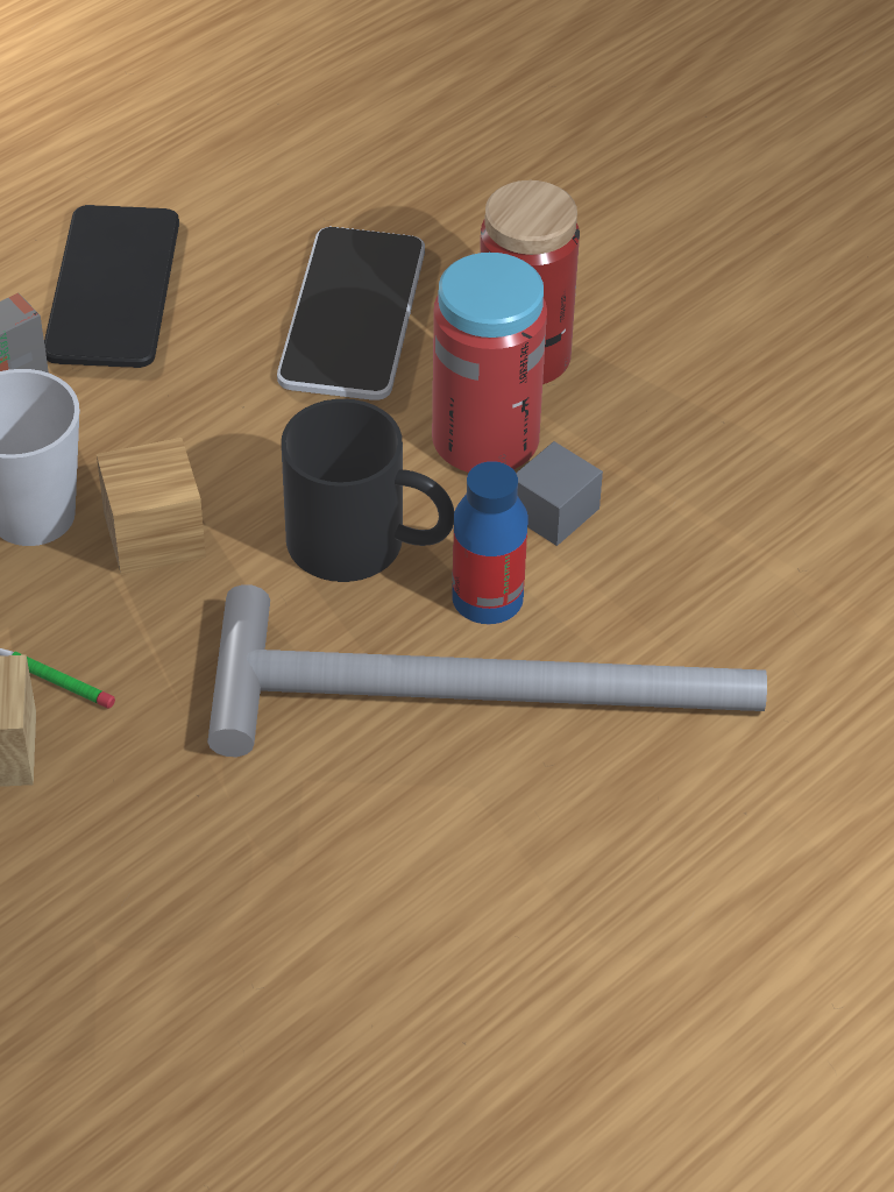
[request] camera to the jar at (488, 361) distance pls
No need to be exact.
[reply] roughly 155 cm
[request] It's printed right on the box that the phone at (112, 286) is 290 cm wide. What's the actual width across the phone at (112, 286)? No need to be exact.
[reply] I think there's been a mix-up: it looks like 8 cm, not 290 cm.
